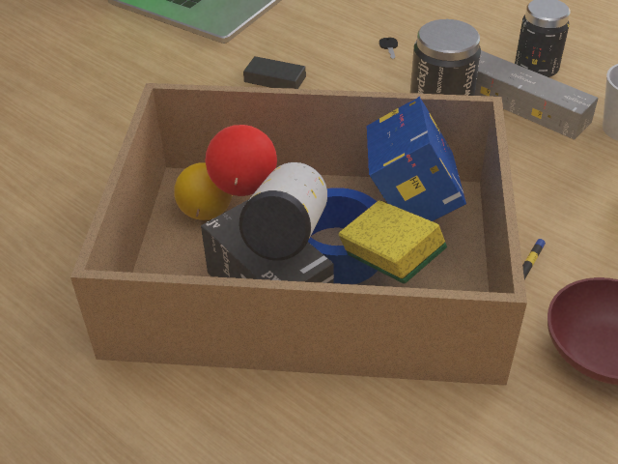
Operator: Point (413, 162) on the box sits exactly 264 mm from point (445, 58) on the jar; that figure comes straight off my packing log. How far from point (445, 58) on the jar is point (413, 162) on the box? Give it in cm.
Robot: 26.4 centimetres
